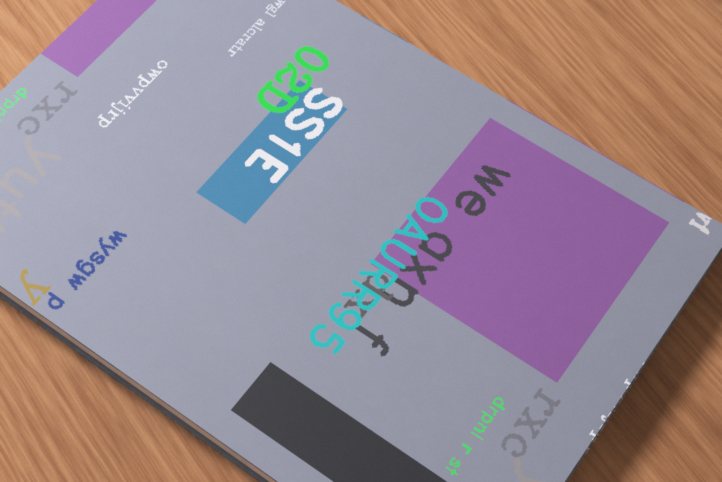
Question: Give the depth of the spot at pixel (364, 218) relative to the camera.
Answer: I'd estimate 16.9 inches.

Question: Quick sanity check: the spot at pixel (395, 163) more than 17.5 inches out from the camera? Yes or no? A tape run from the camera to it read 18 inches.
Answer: Yes.

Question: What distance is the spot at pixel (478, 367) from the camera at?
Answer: That's 16.6 inches.

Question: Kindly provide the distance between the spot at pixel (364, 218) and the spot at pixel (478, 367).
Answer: Straight line: 2.5 inches.

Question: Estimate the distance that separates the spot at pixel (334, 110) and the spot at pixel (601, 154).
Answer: I get 3.6 inches.

